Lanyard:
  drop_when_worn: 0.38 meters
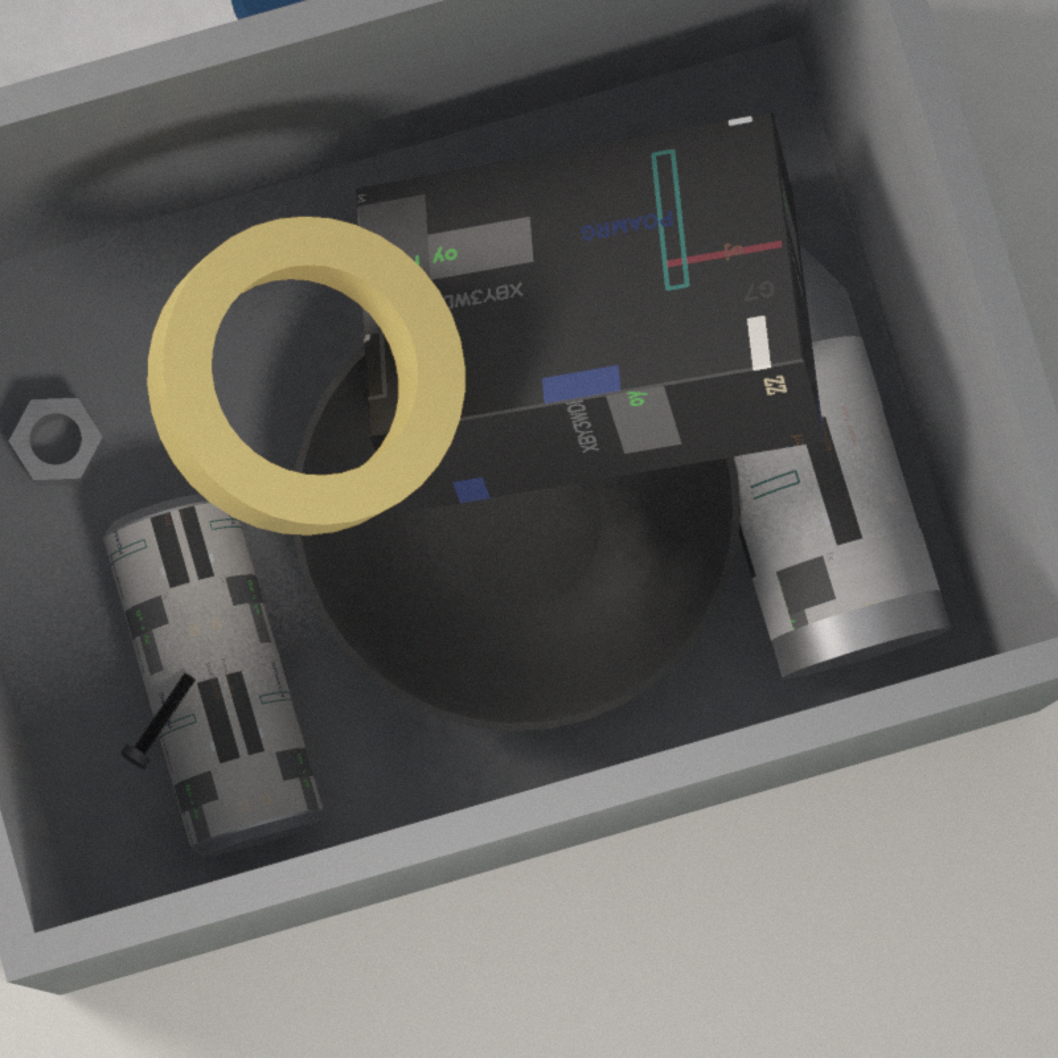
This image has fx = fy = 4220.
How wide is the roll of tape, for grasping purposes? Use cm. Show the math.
Depth: about 149.9 cm
Opposite edges: (182, 472), (429, 281)
Size in the image = sqrt((429 - 182)^2 + (472 - 281)^2) = 312 px
True size = depth * size in the image / focal length = 149.9 * 312 / 4220 = 11.1 cm
